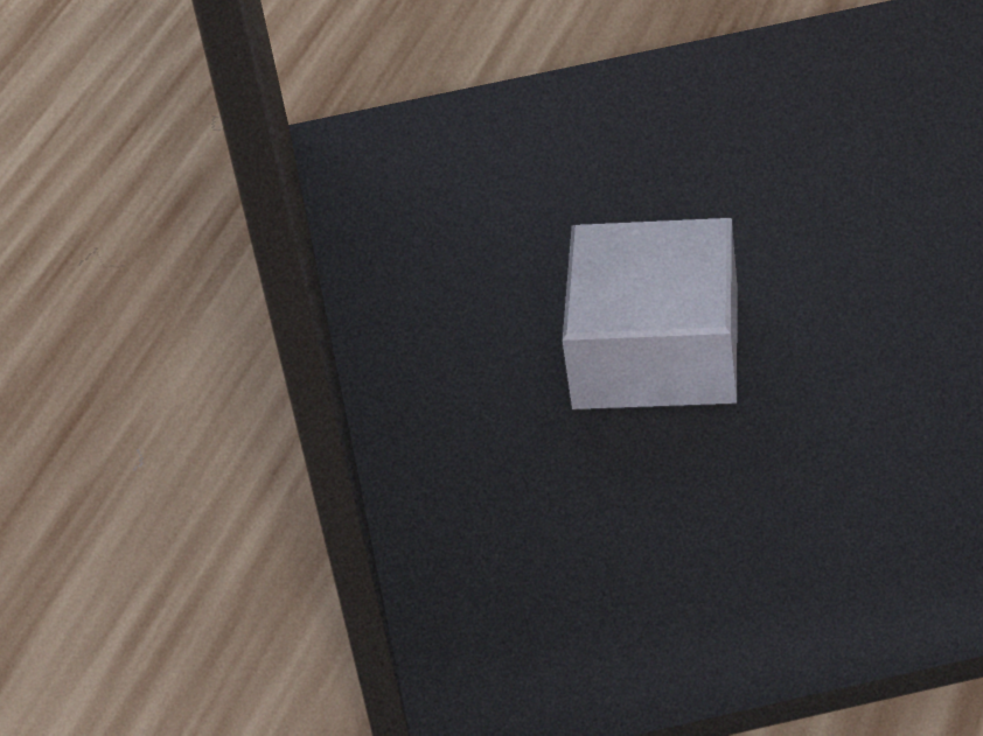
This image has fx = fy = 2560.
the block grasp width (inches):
1
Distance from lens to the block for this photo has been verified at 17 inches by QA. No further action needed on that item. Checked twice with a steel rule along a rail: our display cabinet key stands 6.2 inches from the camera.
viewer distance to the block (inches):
17
